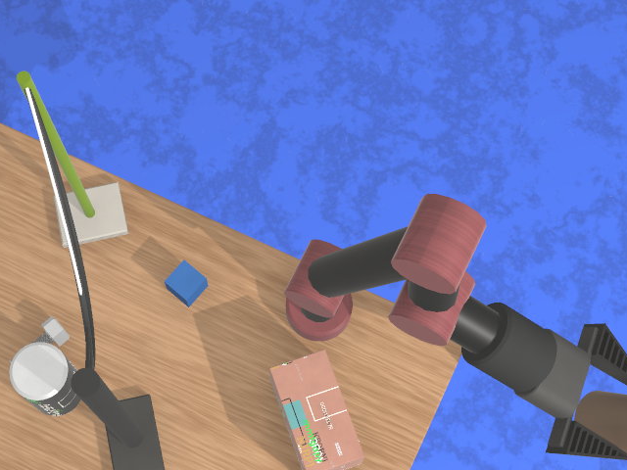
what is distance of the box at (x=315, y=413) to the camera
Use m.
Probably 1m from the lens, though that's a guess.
1.42m

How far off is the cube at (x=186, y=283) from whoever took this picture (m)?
1.51m

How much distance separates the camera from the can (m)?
1.4m

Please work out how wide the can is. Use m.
0.06m

